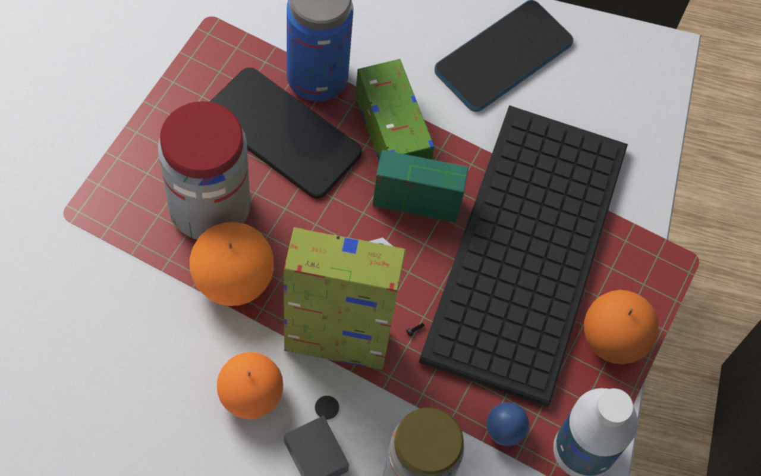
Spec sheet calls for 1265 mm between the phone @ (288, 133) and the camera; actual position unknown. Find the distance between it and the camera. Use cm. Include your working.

Real size ≈ 15.9 cm
Edges: (224, 88), (342, 176)
Size in pixels = √((342 - 224)² + (176 - 88)²) = 147 px
Focal length ≈ 1320 px
Depth = focal length · real size / size in pixels = 1320 · 15.9 / 147 = 142.8 cm
